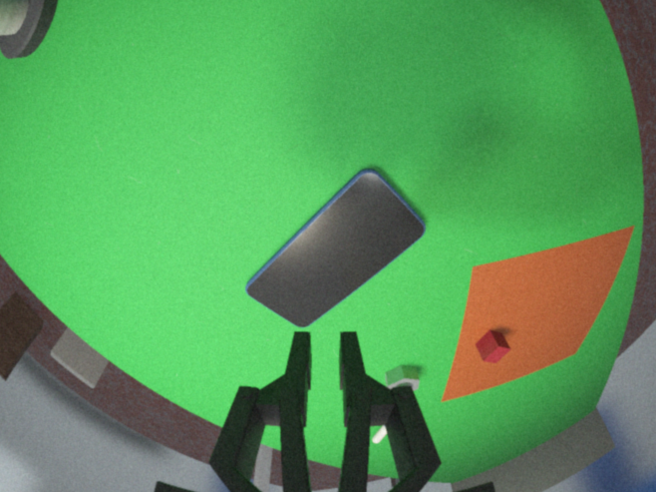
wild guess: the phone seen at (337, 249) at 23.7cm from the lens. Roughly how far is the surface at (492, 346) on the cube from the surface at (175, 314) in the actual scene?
approx 35.1cm
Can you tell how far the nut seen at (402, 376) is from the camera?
About 29.4cm from the camera.
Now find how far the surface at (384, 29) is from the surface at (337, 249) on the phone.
About 16.2cm, straight-line.
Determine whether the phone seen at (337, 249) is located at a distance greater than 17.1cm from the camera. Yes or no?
yes
